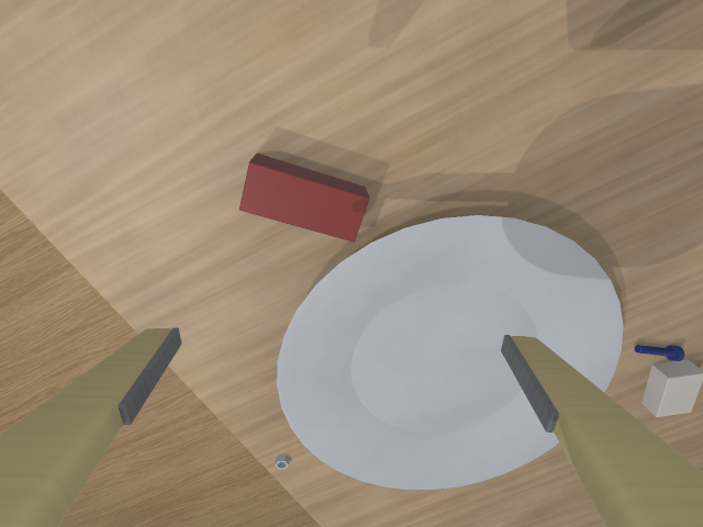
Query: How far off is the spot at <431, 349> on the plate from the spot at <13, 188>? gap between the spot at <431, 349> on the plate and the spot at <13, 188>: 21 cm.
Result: 21 cm.
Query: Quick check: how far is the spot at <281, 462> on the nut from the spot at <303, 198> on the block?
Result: Approximately 18.4 cm.
